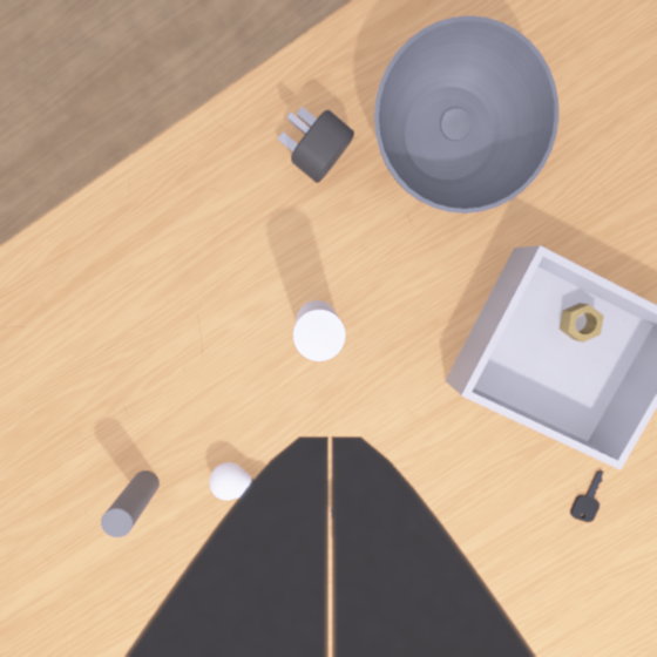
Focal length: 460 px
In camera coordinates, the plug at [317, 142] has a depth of 31.1 centimetres.
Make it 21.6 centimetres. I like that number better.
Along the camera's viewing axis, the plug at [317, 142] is 31.1 centimetres out.
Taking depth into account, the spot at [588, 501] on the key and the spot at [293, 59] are 41.9 centimetres apart.
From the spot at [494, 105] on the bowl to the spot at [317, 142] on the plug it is 13.5 centimetres.
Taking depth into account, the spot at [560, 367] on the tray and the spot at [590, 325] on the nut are 4 centimetres apart.
